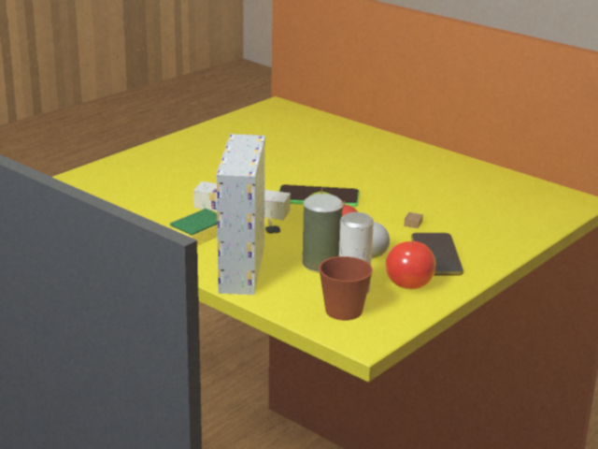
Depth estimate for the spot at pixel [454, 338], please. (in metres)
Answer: Close to 2.6 meters.
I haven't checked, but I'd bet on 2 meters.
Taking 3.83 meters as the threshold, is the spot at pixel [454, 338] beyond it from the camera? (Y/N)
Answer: N
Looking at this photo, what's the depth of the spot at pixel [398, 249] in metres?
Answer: Around 1.85 meters.
